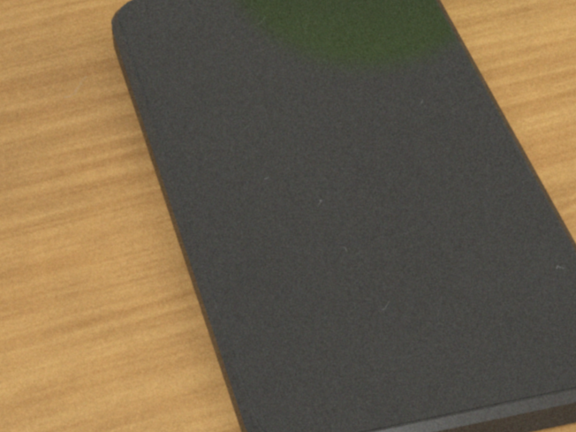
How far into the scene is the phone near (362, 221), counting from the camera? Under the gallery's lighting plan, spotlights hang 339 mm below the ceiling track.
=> 414 mm
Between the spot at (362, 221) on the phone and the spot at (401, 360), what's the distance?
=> 40 mm
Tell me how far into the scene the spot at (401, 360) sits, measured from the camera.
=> 384 mm
